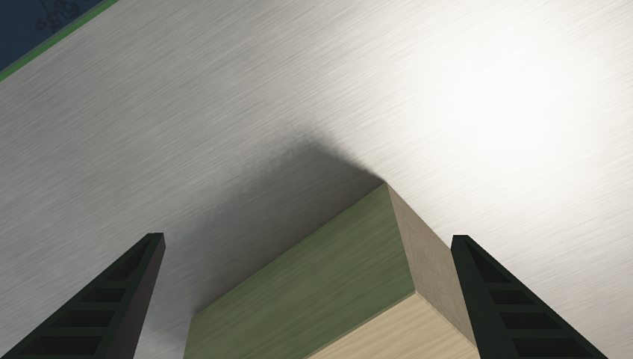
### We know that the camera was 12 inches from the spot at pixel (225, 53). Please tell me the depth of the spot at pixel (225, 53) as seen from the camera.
In camera coordinates, the spot at pixel (225, 53) has a depth of 12 inches.

